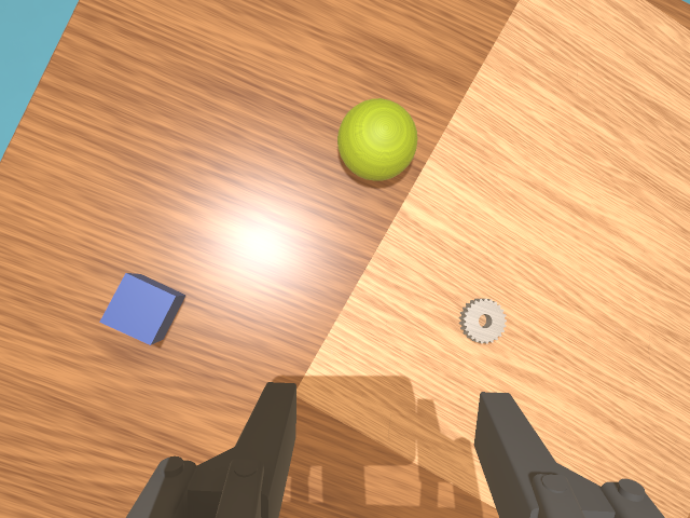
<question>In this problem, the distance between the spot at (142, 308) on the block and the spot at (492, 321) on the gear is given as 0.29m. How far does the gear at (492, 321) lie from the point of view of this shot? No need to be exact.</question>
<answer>0.43m</answer>
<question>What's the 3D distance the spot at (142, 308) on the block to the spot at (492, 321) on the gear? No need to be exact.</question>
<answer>0.29m</answer>
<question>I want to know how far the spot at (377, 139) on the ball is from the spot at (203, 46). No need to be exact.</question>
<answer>0.18m</answer>
